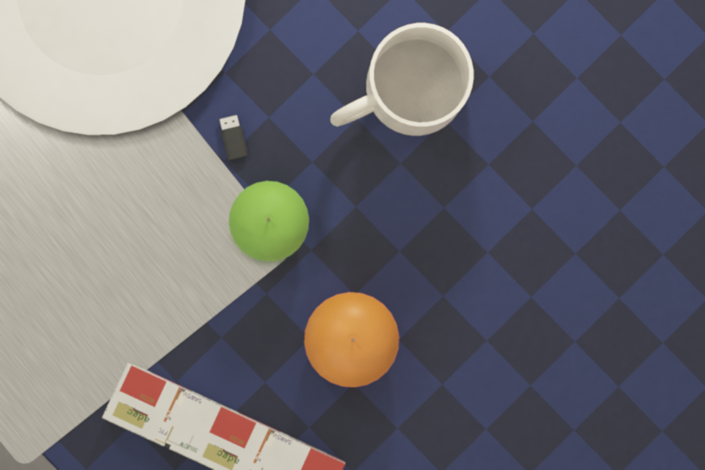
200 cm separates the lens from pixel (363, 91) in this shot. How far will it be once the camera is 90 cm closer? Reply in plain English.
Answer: It works out to 110 cm.
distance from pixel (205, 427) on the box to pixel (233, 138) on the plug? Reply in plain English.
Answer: Pixel (205, 427) on the box and pixel (233, 138) on the plug are 24 cm apart.
